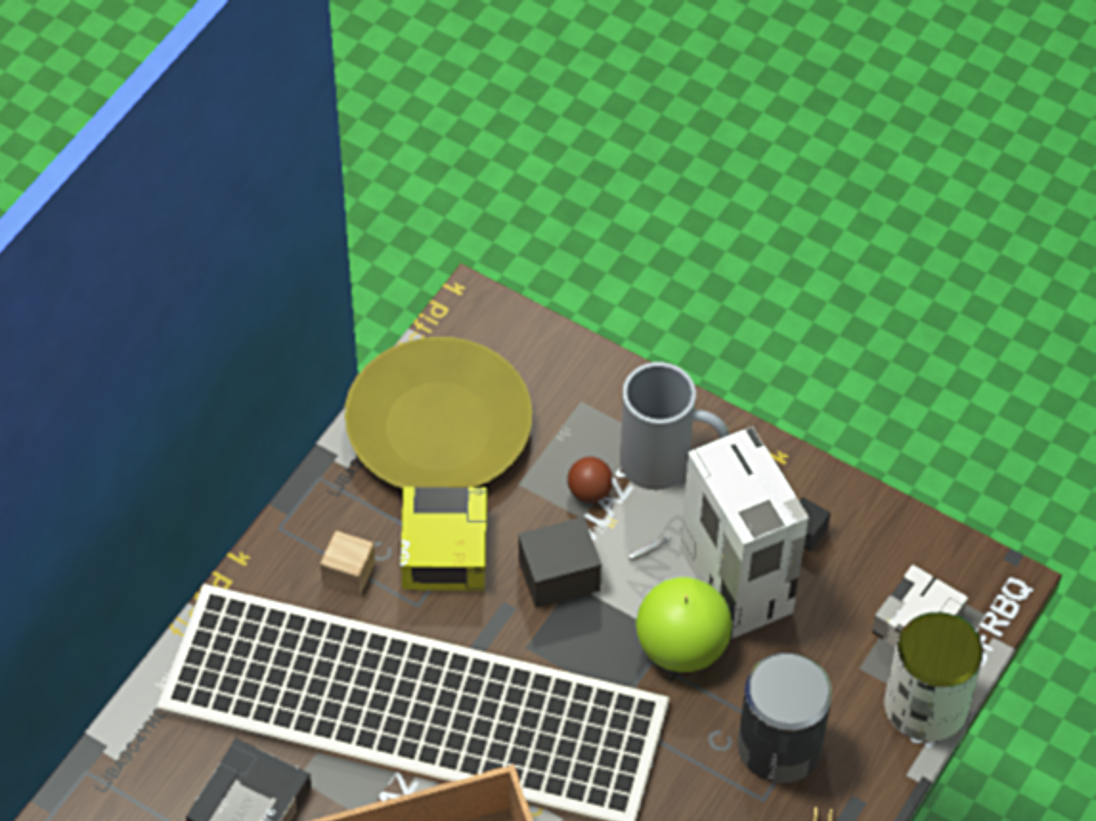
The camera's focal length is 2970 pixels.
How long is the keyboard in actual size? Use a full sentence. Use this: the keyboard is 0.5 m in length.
The true length of the keyboard, not its pixel size, is 0.5 m.
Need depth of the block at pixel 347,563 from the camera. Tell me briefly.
The depth of the block at pixel 347,563 is 3.08 m.
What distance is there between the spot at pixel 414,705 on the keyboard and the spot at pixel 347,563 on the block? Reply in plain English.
Straight-line distance, the spot at pixel 414,705 on the keyboard to the spot at pixel 347,563 on the block: 0.17 m.
